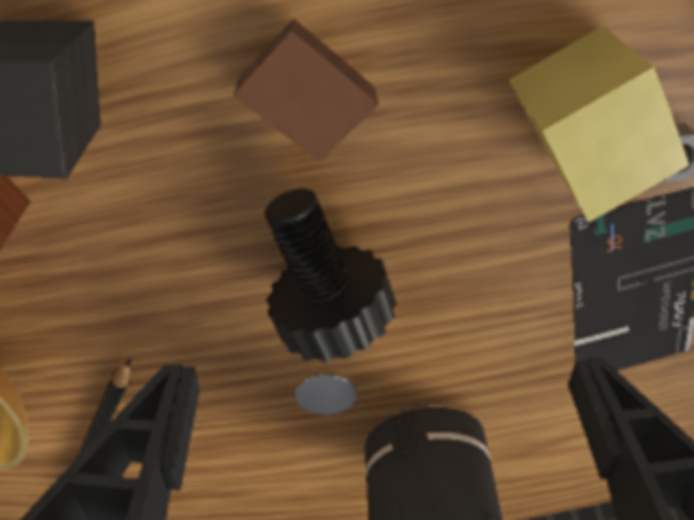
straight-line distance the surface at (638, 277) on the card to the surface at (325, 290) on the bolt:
120 mm
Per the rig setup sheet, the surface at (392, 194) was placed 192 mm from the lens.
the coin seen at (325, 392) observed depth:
245 mm
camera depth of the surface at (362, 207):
195 mm
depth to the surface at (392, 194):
192 mm
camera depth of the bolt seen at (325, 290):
182 mm
